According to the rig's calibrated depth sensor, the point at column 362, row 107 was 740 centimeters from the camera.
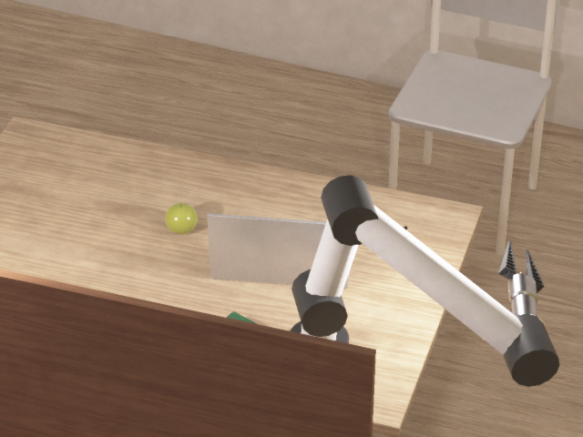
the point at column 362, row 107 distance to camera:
740 centimeters.
